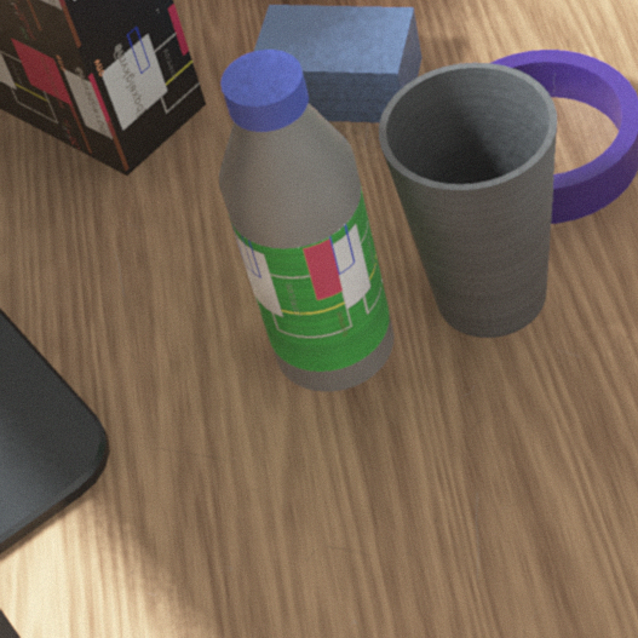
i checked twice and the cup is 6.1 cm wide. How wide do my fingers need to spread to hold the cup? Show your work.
True size: about 6.1 cm (your figure)
No estimate is needed, so the answer is 6.1 cm.
